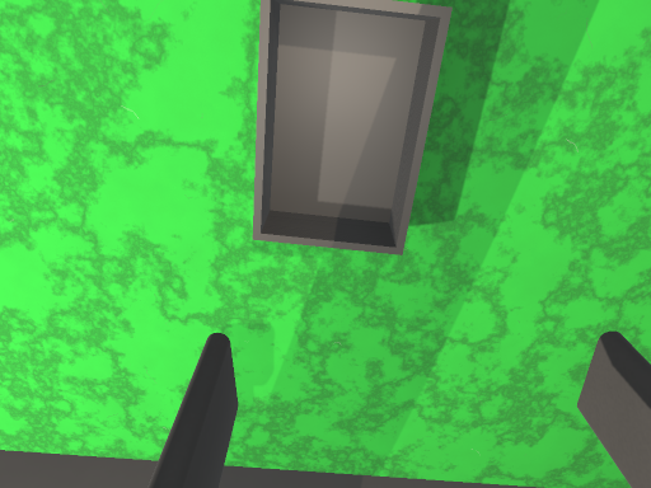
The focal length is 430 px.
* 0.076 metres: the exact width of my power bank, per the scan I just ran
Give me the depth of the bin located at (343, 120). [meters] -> Around 0.35 metres
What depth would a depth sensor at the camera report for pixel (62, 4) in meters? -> Around 0.323 metres
